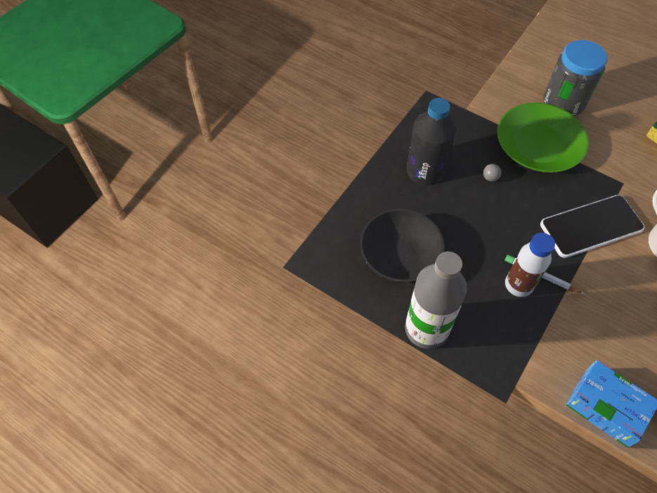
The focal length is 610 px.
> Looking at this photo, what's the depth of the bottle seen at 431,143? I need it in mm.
Around 904 mm.
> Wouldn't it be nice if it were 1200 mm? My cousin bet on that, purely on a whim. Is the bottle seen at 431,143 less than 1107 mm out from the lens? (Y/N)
Y.
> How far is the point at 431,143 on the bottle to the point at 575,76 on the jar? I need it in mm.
Around 287 mm.
